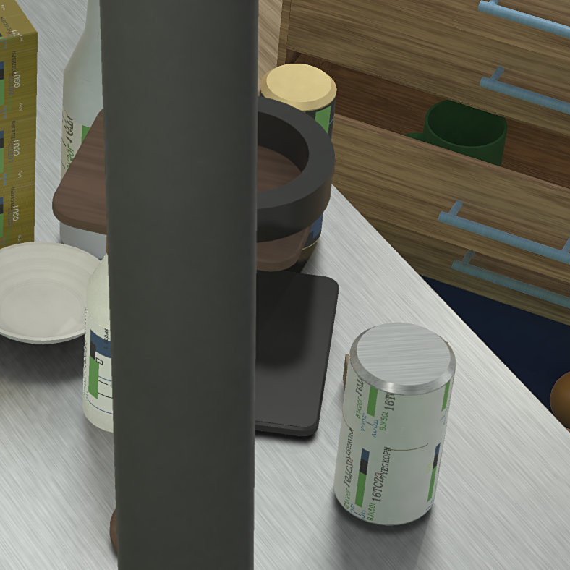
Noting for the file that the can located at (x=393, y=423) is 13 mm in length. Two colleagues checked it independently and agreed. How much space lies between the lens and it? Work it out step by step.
13 mm can't be right, so I'll go by the picture.
Physical span: about 13.3 cm
Endpoints: (382, 524), (407, 323)
Span in the image = sqrt((407 - 382)^2 + (524 - 323)^2) = 203 px
Focal length: about 2600 px
Depth = focal length * physical span / span in the image = 2600 * 13.3 / 203 = 170.3 cm
